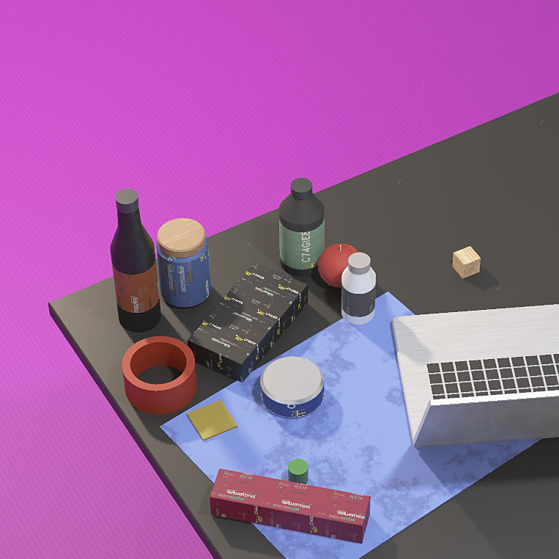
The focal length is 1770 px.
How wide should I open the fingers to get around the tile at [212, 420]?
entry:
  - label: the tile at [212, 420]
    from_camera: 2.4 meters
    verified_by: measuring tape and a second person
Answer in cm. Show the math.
Distance from the camera ≈ 240.0 cm (your figure)
Opposite edges: (195, 427), (229, 413)
Size in the image = sqrt((229 - 195)^2 + (427 - 413)^2) = 37 px
True size = distance from the camera * size in the image / focal length = 240.0 * 37 / 1770 = 5.0 cm
